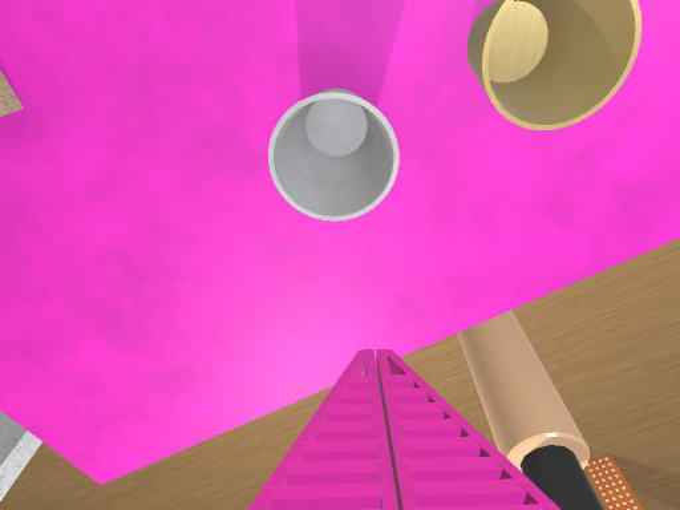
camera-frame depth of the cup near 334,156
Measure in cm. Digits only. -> 33
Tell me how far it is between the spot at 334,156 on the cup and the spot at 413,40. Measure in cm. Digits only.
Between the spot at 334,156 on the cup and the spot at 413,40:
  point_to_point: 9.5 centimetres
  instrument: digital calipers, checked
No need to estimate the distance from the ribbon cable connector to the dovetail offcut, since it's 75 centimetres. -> 9.5
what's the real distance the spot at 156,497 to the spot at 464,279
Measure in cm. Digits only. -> 161.1
